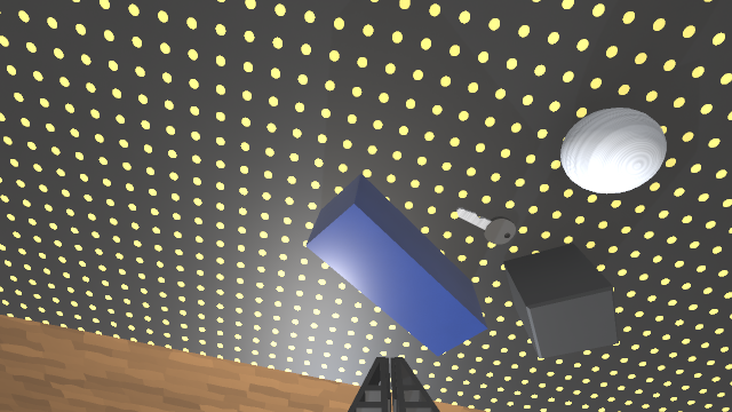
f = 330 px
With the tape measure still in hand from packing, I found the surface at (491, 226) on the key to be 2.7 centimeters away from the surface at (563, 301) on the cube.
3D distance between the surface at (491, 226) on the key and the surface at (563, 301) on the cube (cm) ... 2.7
